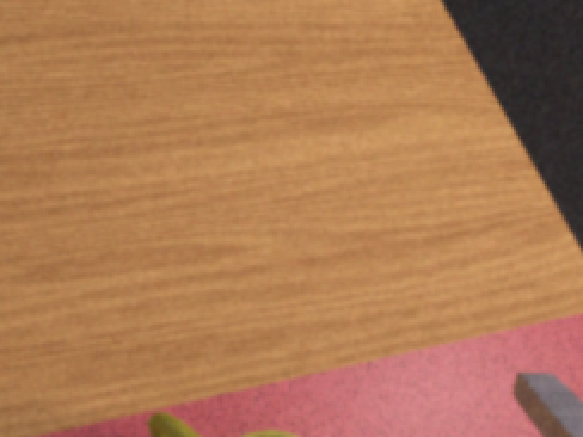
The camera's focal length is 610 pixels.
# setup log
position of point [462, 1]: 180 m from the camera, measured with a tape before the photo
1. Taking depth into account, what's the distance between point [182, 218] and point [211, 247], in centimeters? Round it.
3 centimetres.
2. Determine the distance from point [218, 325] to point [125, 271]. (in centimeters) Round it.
7 centimetres.
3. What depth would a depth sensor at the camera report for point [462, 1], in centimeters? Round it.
I think there's been a mix-up: it looks like 180 centimetres, not 180 m.
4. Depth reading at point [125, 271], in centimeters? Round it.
40 centimetres.
